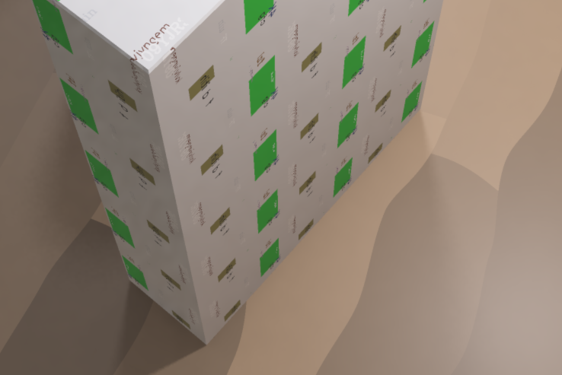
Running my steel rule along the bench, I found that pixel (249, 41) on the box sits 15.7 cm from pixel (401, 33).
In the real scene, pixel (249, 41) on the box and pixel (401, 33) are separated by 15.7 cm, point to point.
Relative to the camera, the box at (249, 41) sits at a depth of 40.2 cm.
